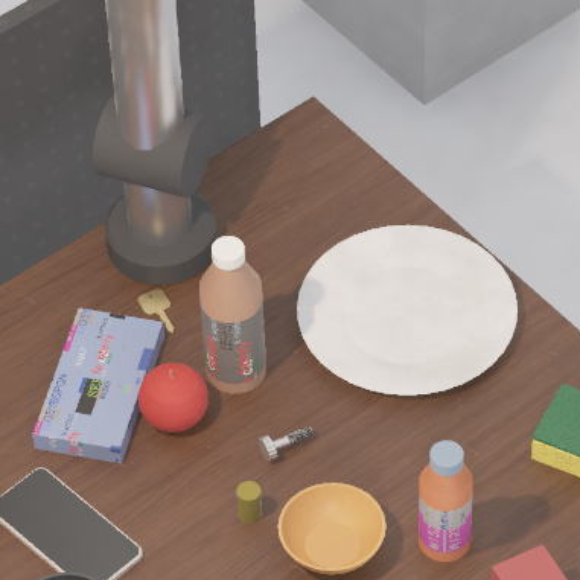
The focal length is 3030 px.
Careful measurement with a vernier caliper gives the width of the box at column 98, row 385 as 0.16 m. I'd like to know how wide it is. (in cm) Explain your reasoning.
Real span = 16.0 cm (given)
There's nothing to calculate: the width is 16.0 cm.
